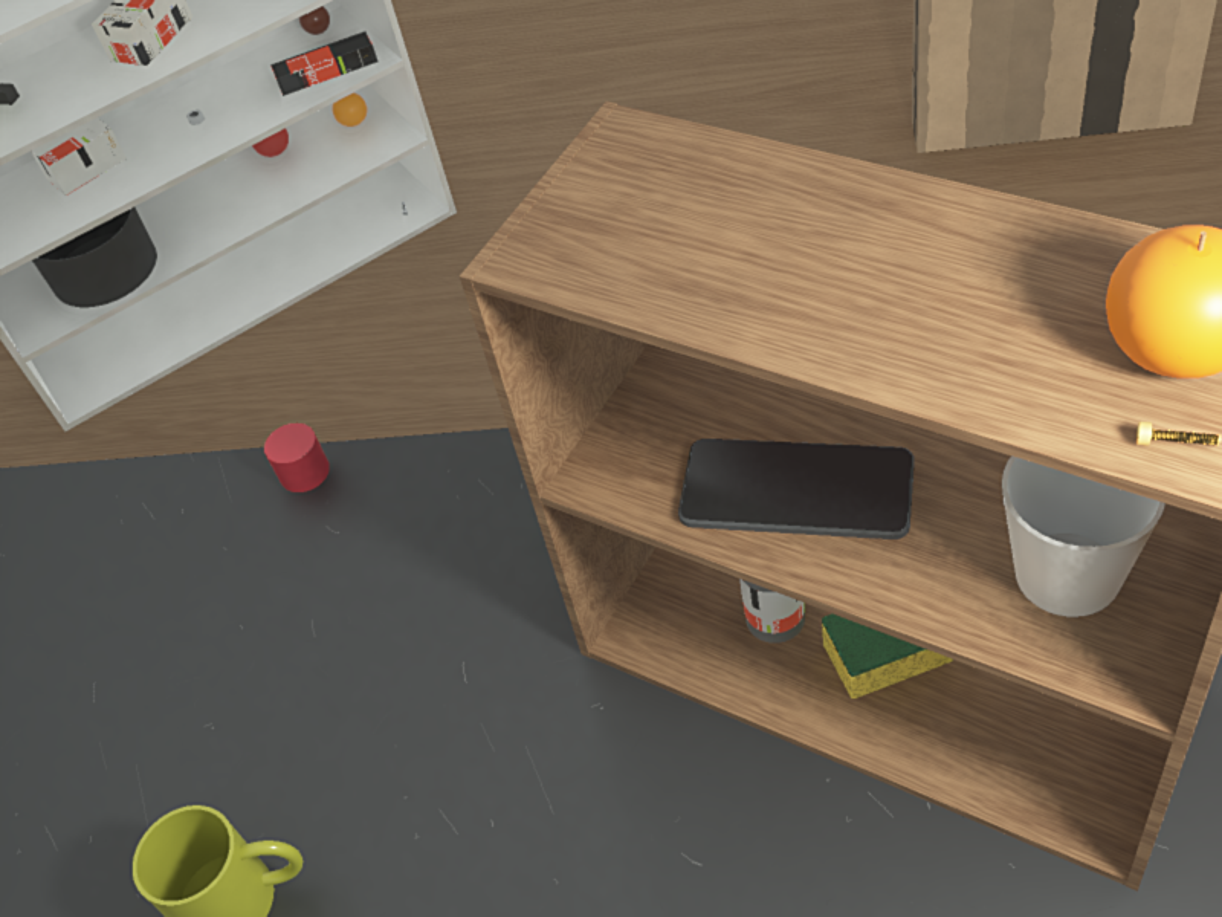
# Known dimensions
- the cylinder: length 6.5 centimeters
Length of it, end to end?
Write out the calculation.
True span ≈ 6.5 cm (as stated)
Answer: 6.5 cm
